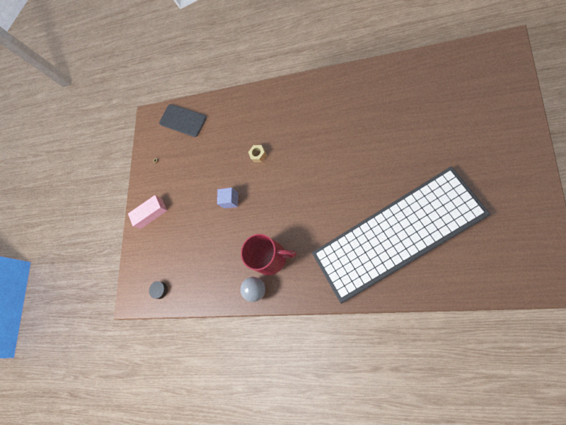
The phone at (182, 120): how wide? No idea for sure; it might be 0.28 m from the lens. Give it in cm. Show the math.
Distance ≈ 116.3 cm
Edge pixels: (179, 131), (186, 109)
Apparent size = √((186 - 179)² + (131 - 109)²) = 23 px
Focal length ≈ 410 px
Physical size = distance · apparent size / focal length = 116.3 · 23 / 410 = 6.5 cm
